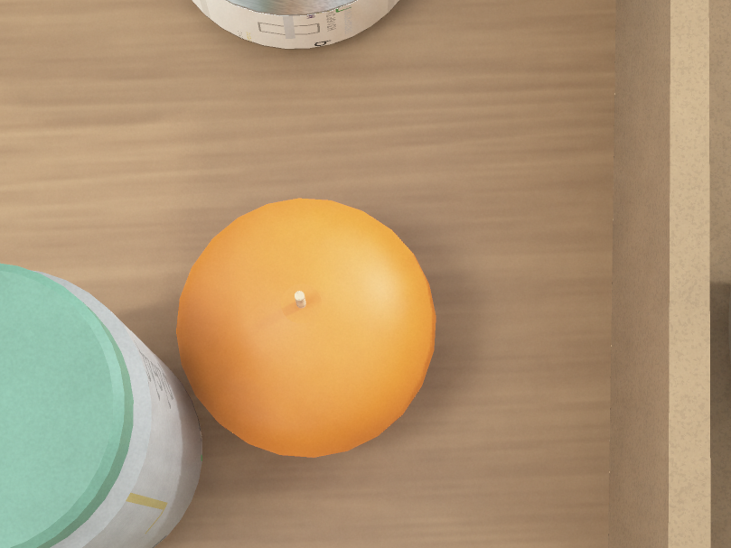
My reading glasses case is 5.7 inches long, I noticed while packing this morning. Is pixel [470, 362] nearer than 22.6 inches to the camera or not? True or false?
True.

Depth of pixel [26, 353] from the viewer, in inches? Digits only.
10.5

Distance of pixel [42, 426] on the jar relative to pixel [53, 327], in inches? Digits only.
0.8

